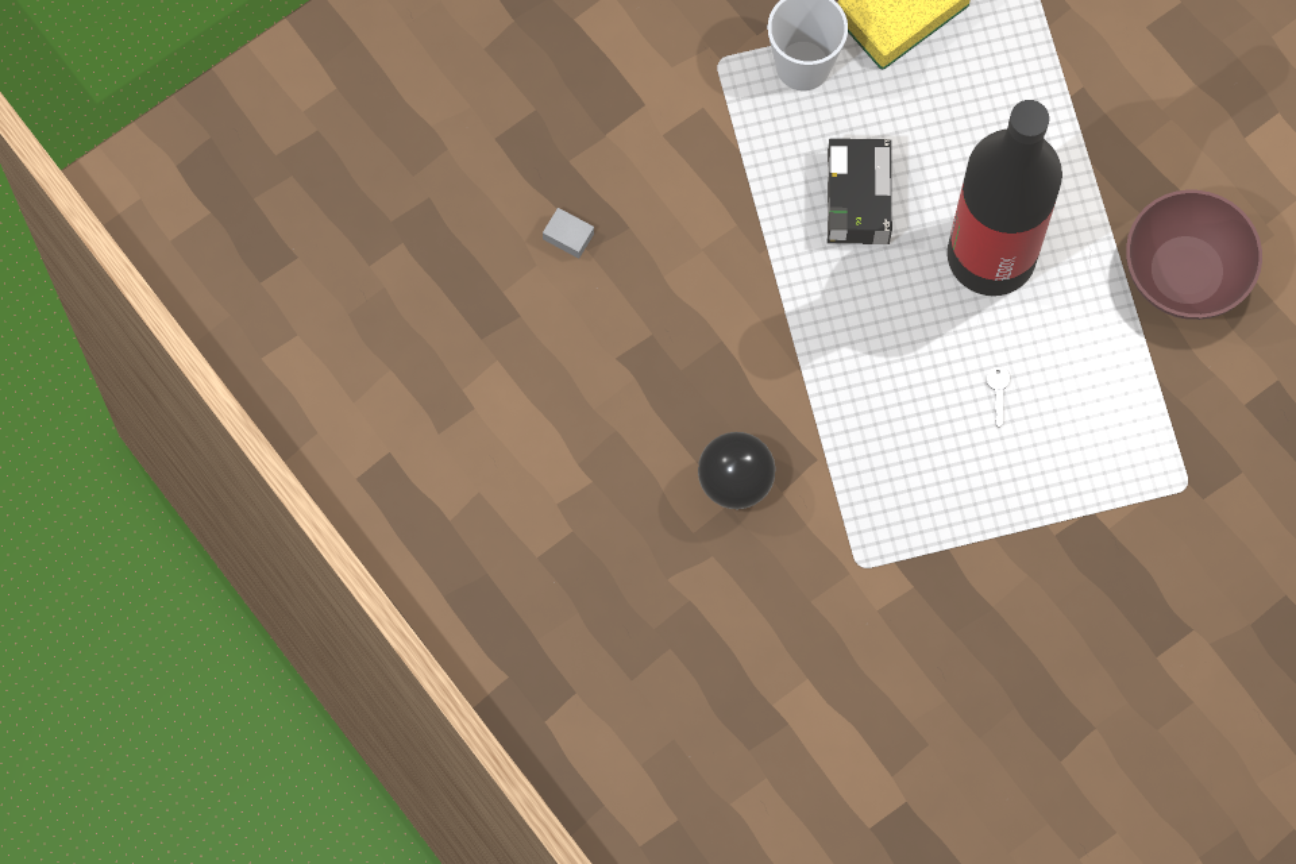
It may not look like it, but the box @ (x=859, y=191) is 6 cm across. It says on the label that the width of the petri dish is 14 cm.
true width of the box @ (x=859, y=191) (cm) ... 6
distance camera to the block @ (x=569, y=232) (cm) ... 349
